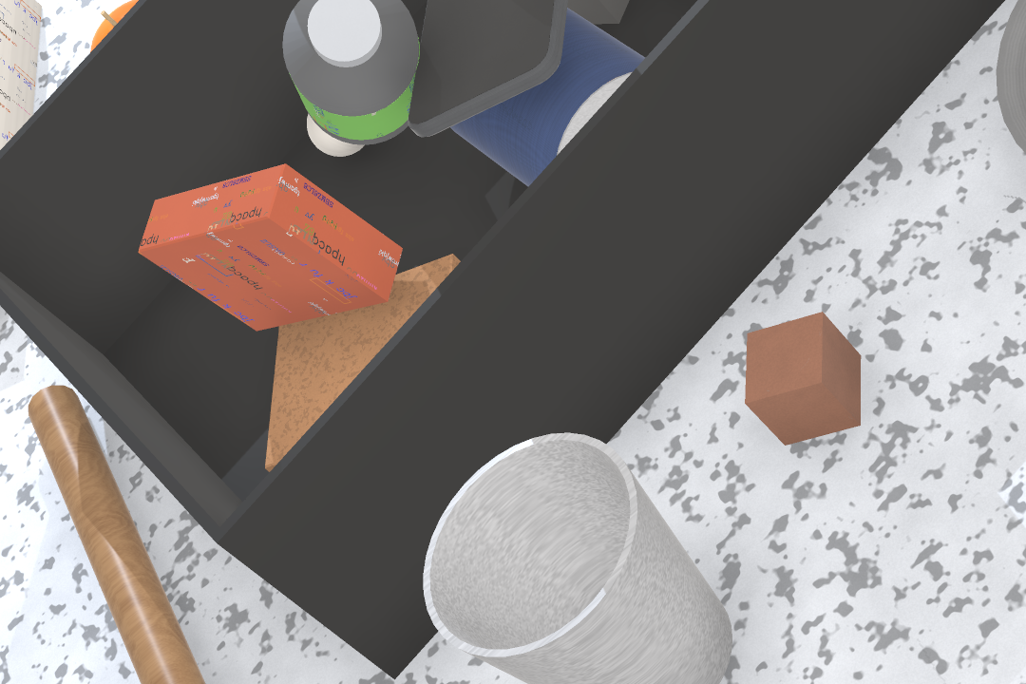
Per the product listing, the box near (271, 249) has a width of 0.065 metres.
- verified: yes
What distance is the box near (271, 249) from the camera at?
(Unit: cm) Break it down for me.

Real size = 6.5 cm (your figure)
Edge pixels: (186, 191), (361, 307)
Size in pixels = sqrt((361 - 186)**2 + (307 - 191)**2) = 210 px
Focal length ~ 2760 px
Depth = focal length * real size / size in pixels = 2760 * 6.5 / 210 = 85.4 cm
